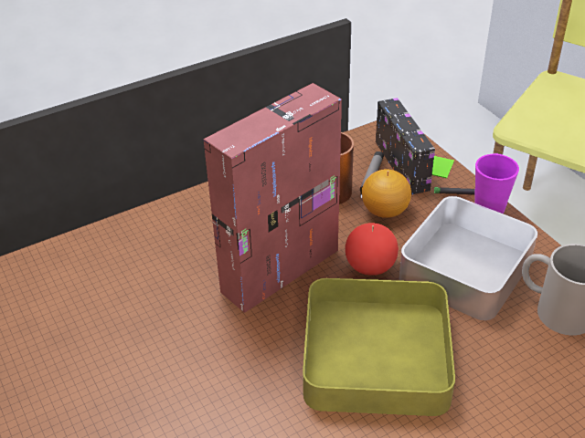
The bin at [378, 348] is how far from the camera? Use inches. 46.1 inches
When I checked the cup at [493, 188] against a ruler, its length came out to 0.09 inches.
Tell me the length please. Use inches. Roughly 3.5 inches. The 0.09 inches figure must have the wrong number or unit.
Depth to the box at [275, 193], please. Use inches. 44.8 inches
